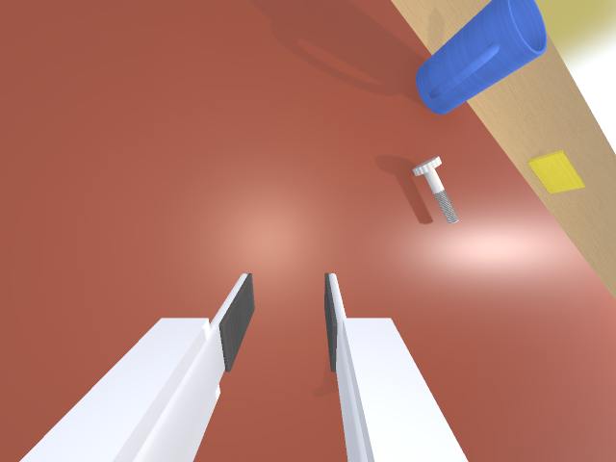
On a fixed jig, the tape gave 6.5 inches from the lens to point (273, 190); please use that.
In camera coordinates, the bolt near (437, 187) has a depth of 8.5 inches.
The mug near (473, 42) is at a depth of 7.6 inches.
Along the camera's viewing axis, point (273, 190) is 6.5 inches out.
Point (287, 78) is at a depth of 7.1 inches.
